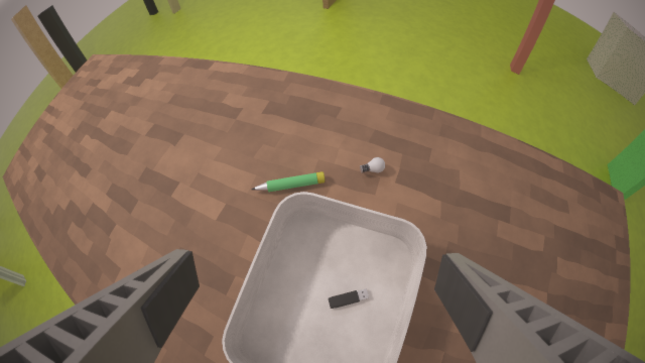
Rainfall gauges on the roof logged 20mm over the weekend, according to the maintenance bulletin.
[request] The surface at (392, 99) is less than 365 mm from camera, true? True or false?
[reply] false
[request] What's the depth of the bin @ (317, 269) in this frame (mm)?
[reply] 326
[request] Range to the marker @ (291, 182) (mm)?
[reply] 374
